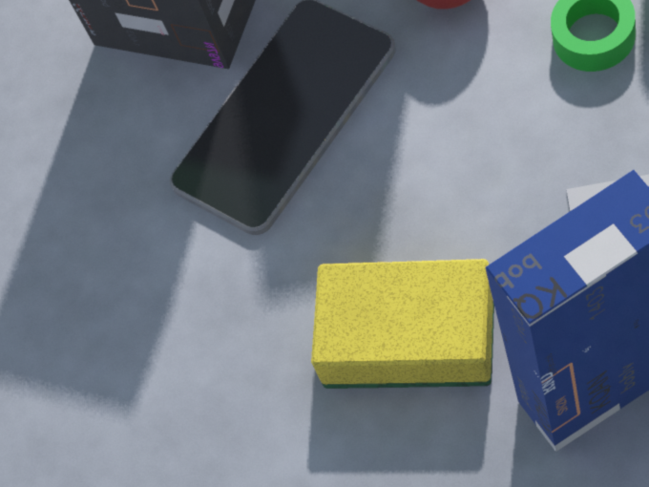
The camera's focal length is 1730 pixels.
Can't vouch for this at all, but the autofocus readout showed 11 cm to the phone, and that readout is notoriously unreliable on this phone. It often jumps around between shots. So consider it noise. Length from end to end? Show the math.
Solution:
Depth ≈ 107.4 cm
Endpoints: (211, 213), (352, 17)
Span in pixels = √((352 − 211)² + (213 − 17)²) = 241 px
True span = depth × span in pixels ÷ focal length = 107.4 × 241 ÷ 1730 = 15.0 cm
